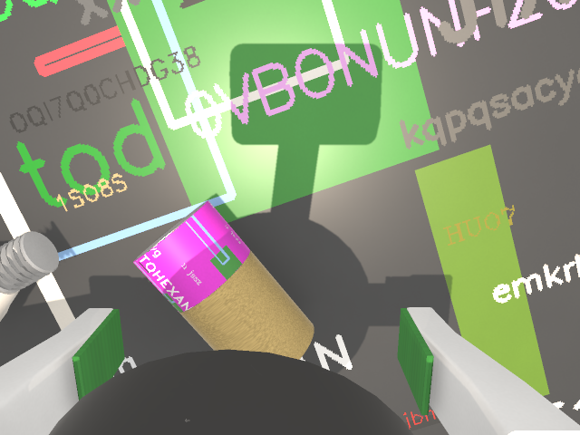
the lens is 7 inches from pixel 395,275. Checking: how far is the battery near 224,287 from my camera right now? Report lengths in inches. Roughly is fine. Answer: 6 inches
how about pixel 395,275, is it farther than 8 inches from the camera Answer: no
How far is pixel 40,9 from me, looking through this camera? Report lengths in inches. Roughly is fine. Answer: 6 inches
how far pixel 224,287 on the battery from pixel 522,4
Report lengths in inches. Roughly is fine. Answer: 6 inches
